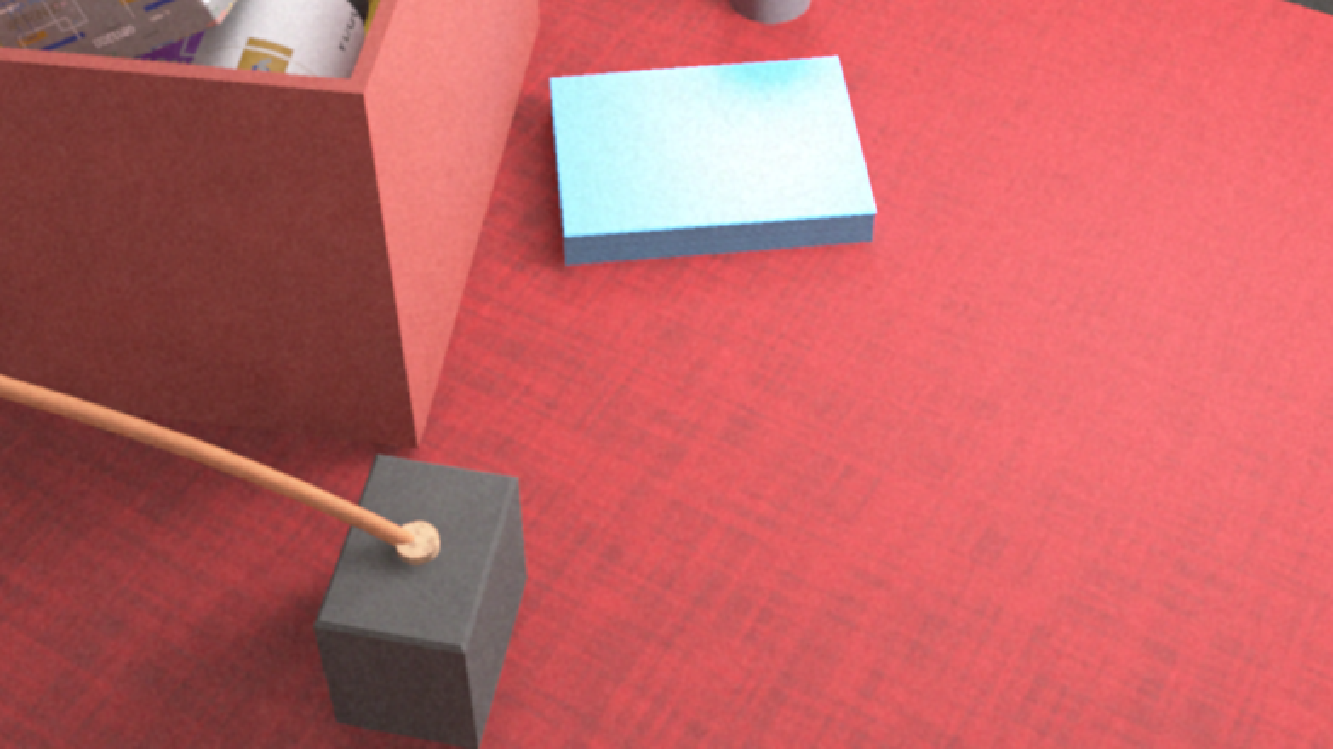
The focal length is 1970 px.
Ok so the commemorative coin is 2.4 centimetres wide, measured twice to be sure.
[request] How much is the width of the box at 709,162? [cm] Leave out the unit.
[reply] 15.2
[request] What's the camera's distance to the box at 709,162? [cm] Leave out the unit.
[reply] 99.2
